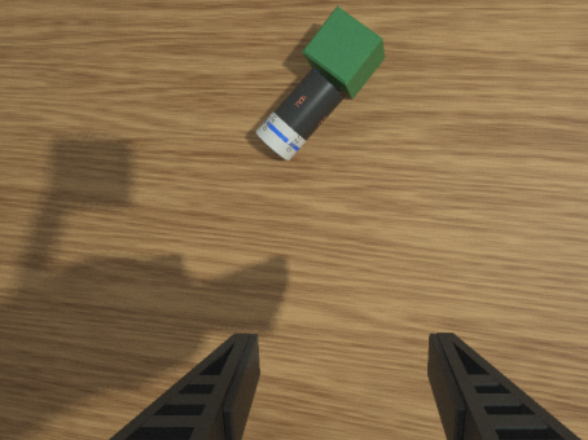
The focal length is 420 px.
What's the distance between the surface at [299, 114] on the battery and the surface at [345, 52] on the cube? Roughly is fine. 0.04 meters.
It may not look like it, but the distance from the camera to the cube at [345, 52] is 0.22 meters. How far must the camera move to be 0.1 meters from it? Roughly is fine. 0.12 meters.
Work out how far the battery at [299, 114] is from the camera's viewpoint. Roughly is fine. 0.23 meters.
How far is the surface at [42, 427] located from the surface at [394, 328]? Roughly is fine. 0.25 meters.
